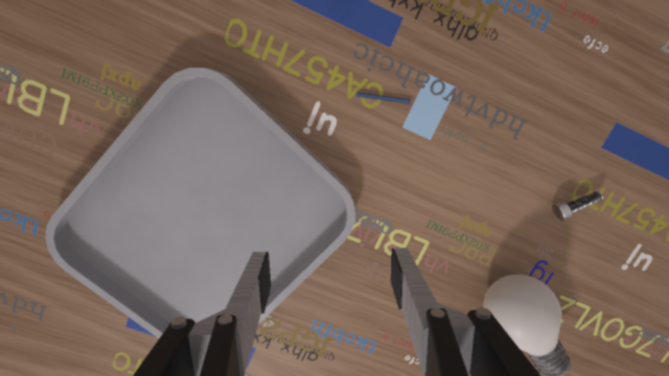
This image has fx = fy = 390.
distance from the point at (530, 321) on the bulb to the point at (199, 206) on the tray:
241 millimeters.
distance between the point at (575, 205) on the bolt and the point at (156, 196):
300 millimeters.
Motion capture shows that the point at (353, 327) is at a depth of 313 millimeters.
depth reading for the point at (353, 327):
313 millimeters.
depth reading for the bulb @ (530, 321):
259 millimeters.
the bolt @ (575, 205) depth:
280 millimeters.
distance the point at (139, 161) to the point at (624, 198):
355 millimeters.
